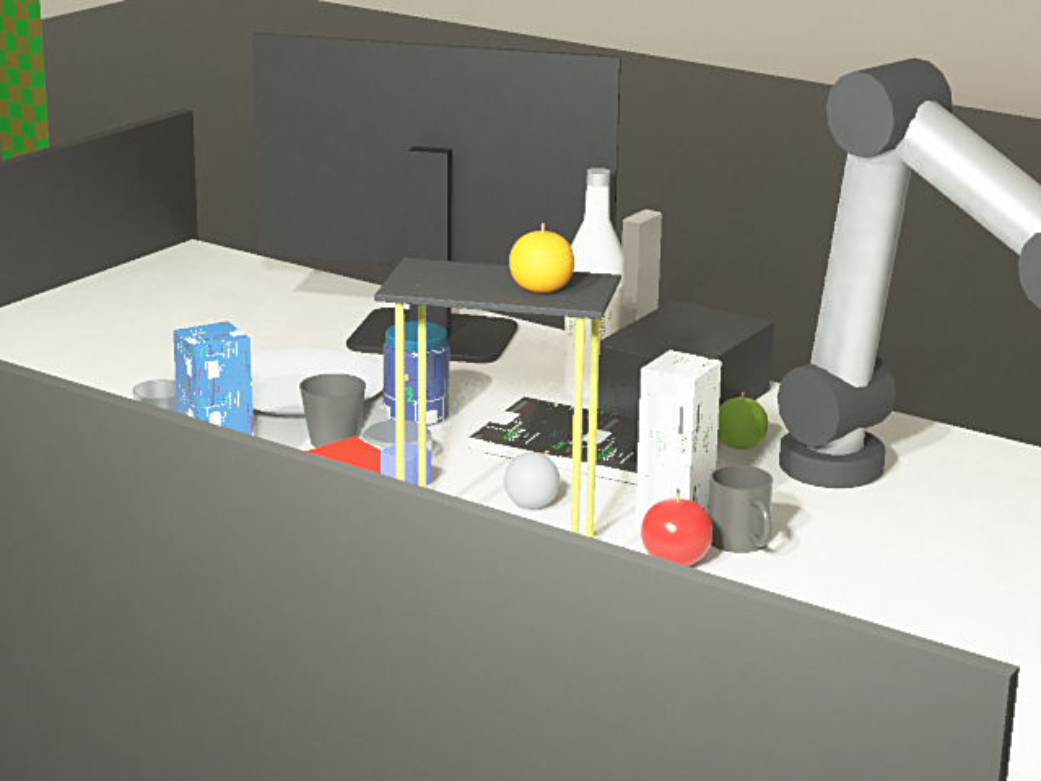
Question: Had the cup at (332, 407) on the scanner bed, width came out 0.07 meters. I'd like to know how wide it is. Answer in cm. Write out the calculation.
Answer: True size ≈ 7.0 cm (as stated)
Answer: 7.0 cm
